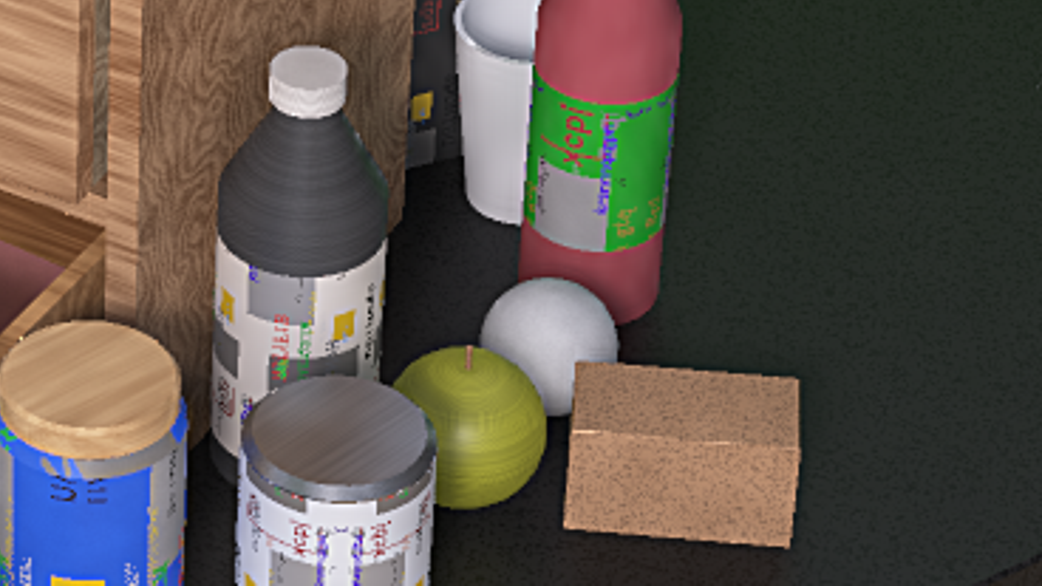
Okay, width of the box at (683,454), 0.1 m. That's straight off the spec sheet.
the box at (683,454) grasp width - 0.1 m
